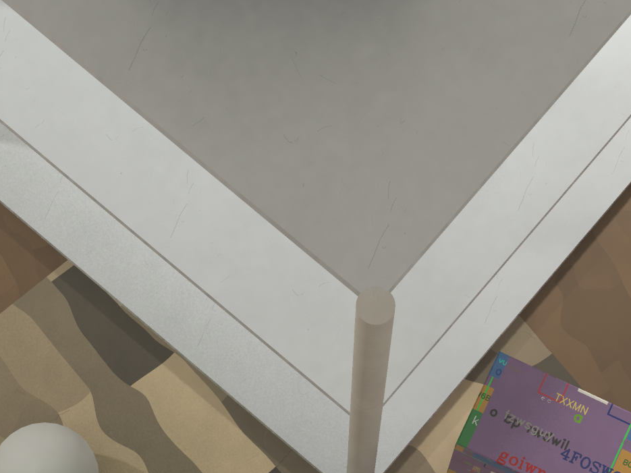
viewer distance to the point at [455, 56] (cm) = 110.7
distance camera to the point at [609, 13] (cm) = 111.1
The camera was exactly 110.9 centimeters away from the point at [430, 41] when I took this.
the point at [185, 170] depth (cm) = 141.1
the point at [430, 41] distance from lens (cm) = 110.9
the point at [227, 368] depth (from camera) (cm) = 169.6
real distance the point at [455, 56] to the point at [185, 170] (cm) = 33.1
